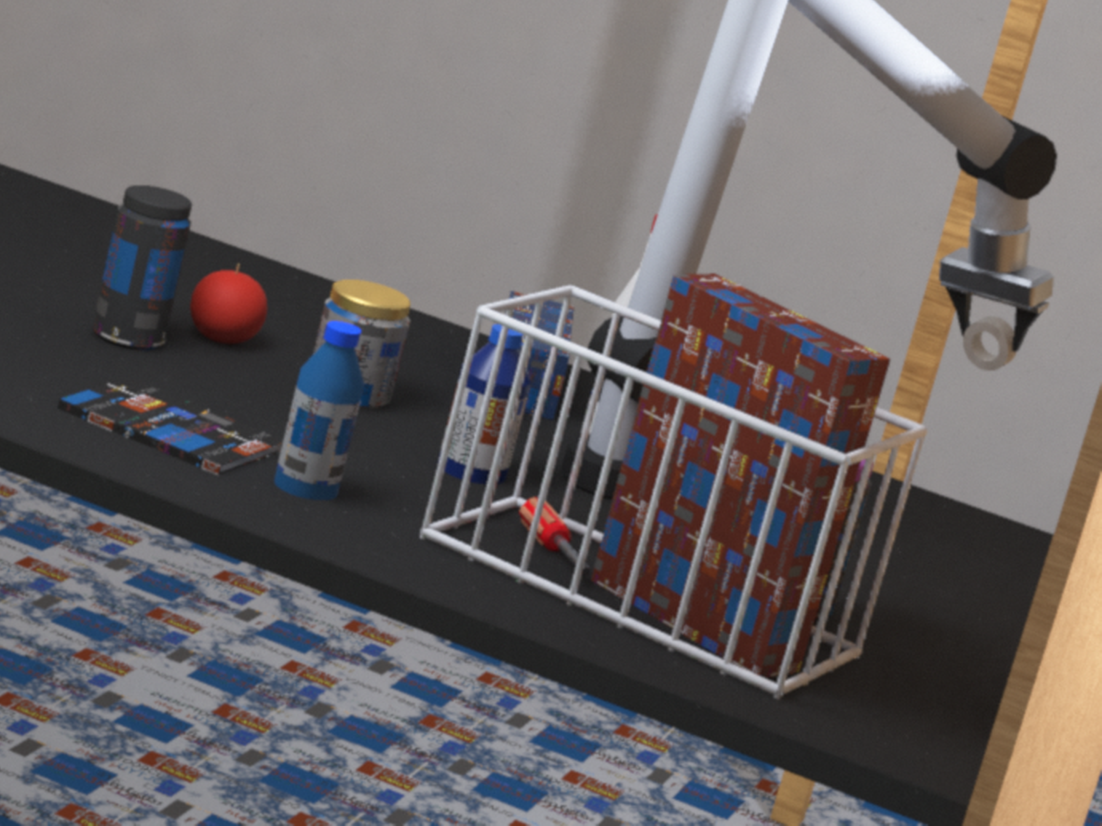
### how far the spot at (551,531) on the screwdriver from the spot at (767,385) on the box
~0.9 ft.

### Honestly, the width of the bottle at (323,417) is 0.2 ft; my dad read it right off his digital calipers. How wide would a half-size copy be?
0.1 ft.

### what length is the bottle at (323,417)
~0.6 ft.

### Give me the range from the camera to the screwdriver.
~10.2 ft.

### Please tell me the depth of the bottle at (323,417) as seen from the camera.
~10.1 ft.

